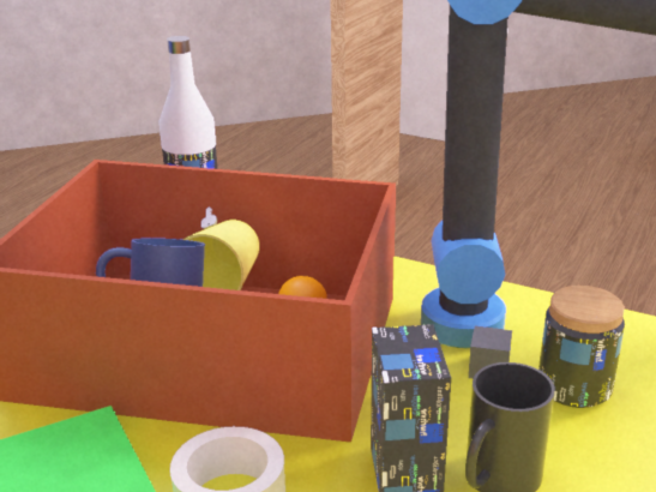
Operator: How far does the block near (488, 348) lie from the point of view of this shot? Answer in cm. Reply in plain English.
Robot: About 101.1 cm from the camera.
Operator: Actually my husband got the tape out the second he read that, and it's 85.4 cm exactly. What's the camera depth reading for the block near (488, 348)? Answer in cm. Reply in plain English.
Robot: Depth: 85.4 cm.
